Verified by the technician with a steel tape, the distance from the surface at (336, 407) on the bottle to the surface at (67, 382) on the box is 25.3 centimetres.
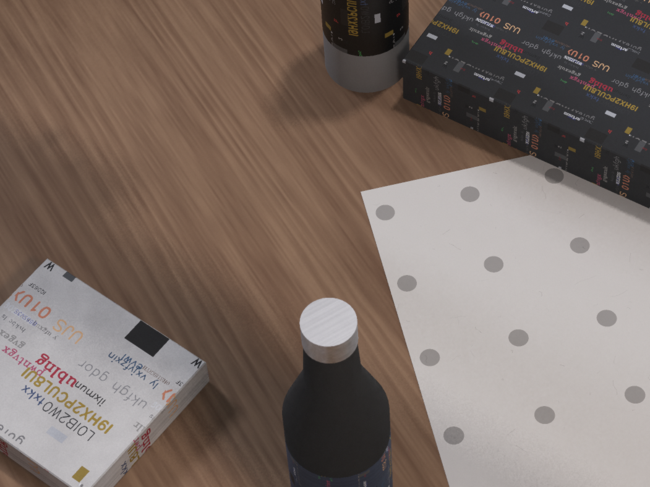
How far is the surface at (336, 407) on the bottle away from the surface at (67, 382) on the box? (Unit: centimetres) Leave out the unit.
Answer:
25.3
